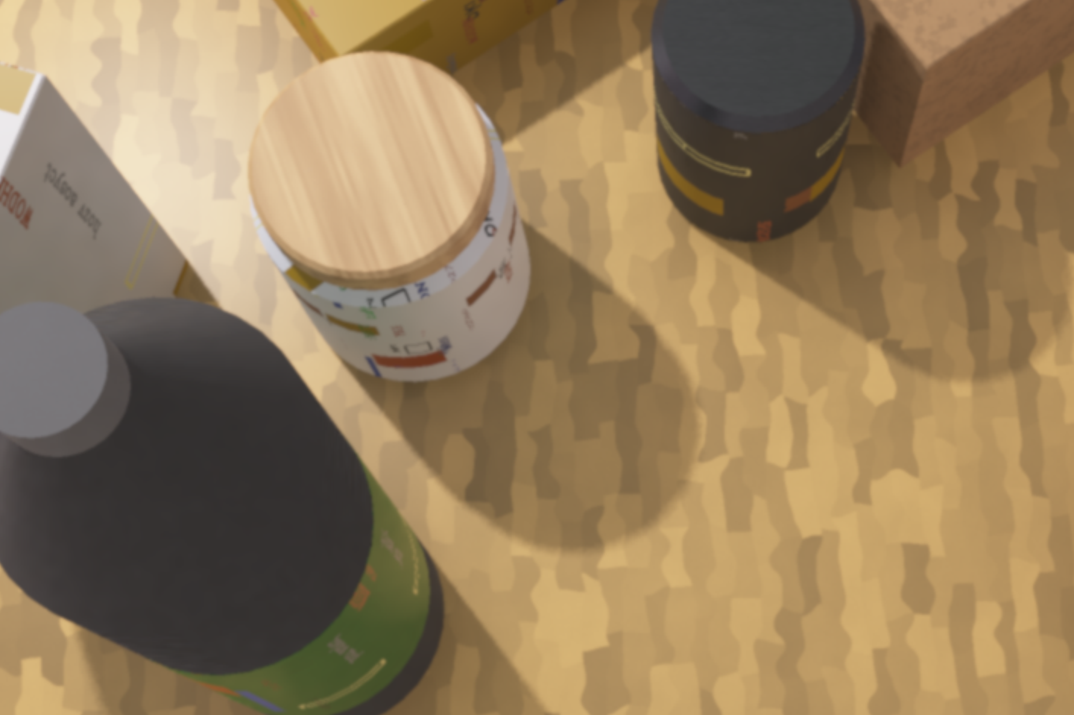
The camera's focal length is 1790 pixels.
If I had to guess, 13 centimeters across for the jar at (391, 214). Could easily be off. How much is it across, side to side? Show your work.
Distance from the camera: about 61.6 cm
Edges: (280, 272), (504, 160)
Size in the image = sqrt((504 - 280)^2 + (272 - 160)^2) = 250 px
Physical size = distance from the camera * size in the image / focal length = 61.6 * 250 / 1790 = 8.6 cm
